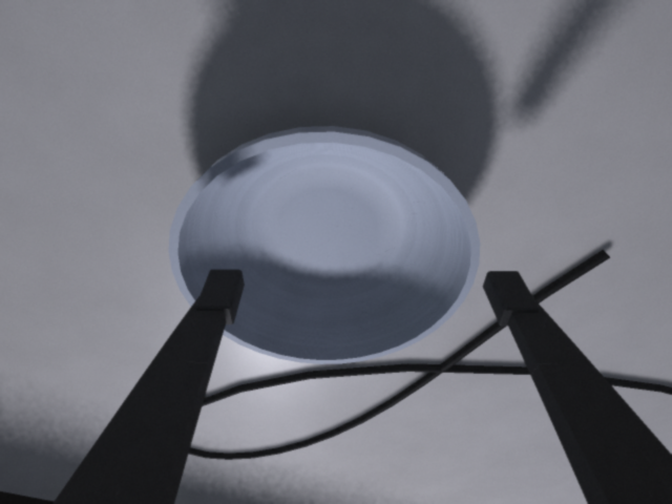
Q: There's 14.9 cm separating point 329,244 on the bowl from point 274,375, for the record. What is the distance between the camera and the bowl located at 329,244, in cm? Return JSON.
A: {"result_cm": 21.7}
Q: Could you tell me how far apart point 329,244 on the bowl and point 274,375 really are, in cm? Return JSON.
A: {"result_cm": 14.9}
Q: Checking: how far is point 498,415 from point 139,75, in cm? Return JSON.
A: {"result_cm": 38.1}
